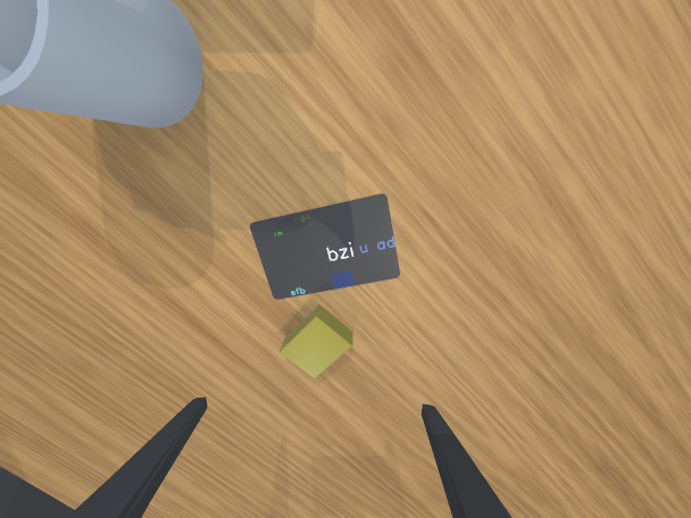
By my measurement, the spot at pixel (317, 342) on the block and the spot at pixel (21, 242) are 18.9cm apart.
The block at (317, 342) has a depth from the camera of 16.3cm.
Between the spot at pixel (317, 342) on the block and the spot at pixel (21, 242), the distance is 18.9cm.
